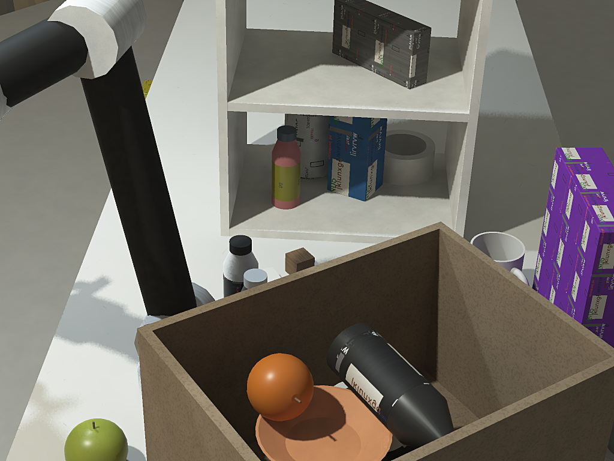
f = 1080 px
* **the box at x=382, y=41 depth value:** 159.7 centimetres
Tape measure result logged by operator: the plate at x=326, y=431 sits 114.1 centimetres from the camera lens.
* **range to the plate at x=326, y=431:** 114.1 centimetres
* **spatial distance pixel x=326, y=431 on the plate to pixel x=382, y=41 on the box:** 67.5 centimetres
